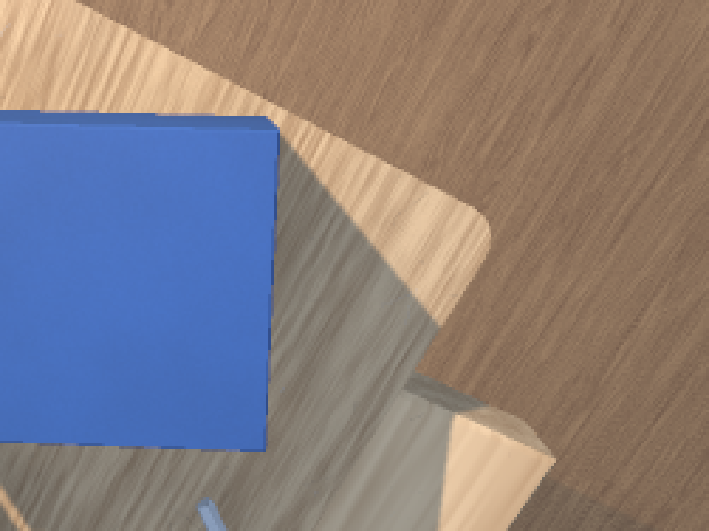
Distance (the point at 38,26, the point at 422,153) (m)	1.01
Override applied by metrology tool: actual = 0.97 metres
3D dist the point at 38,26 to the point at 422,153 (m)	0.97
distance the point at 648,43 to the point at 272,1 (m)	0.58
